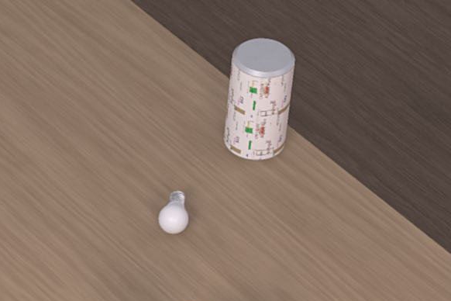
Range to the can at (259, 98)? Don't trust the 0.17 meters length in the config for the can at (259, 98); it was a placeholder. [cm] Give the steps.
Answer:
Actual size ≈ 13.3 cm
Edges: (253, 160), (265, 39)
Apparent size = √((265 − 253)² + (160 − 39)²) = 122 px
Focal length ≈ 2710 px
Distance from the camera = focal length × actual size ÷ apparent size = 2710 × 13.3 ÷ 122 = 295.4 cm
